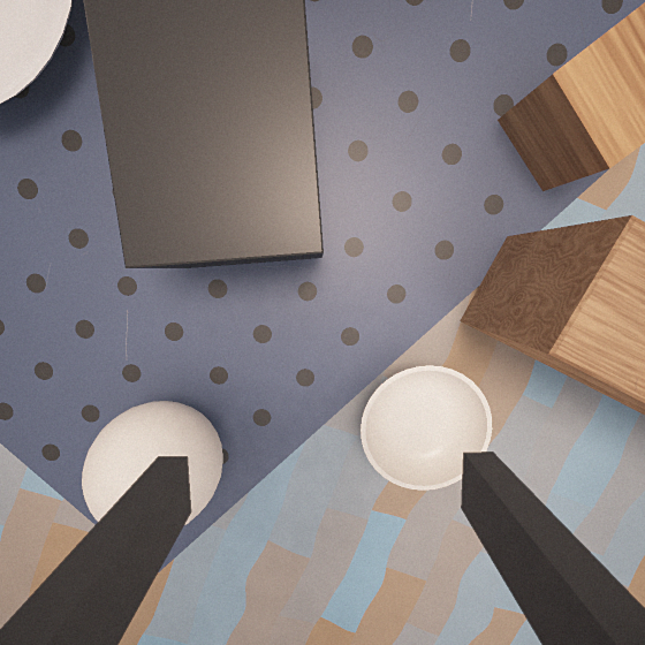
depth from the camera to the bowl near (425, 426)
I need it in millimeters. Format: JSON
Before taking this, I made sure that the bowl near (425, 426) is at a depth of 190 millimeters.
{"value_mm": 190}
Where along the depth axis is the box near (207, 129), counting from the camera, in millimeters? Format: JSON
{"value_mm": 115}
